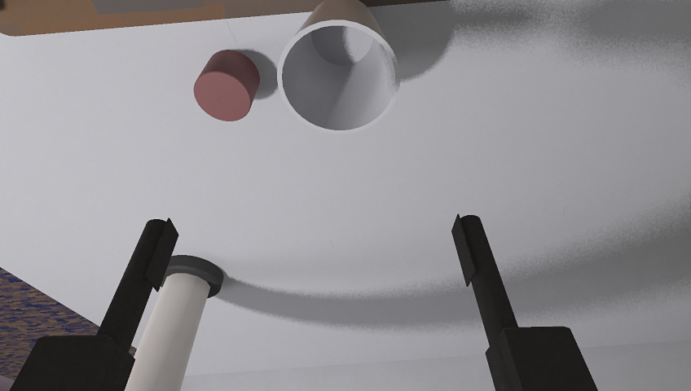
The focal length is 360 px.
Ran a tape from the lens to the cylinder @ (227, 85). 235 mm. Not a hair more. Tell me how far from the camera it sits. 235 mm
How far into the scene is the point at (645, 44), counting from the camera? 241 mm
